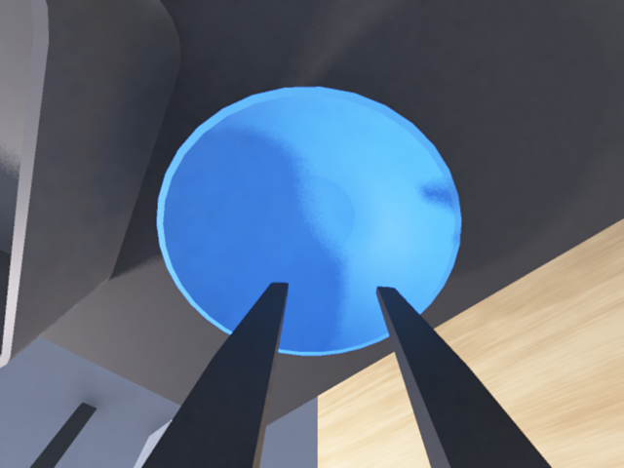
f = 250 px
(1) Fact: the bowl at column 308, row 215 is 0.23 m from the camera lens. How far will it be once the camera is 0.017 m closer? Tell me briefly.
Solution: It works out to 0.213 m.
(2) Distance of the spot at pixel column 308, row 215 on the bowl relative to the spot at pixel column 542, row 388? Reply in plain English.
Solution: Straight-line distance, the spot at pixel column 308, row 215 on the bowl to the spot at pixel column 542, row 388: 0.394 m.
